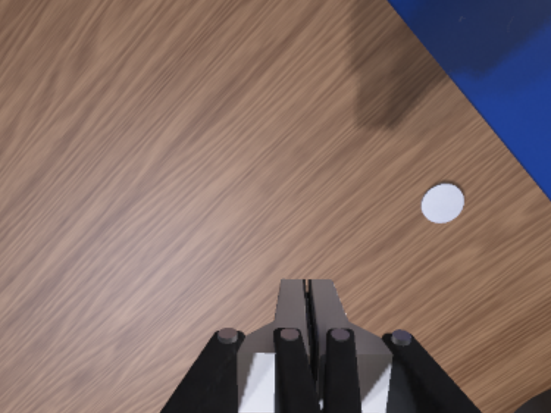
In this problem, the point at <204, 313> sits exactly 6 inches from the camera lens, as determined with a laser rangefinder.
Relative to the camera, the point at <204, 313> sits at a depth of 6 inches.
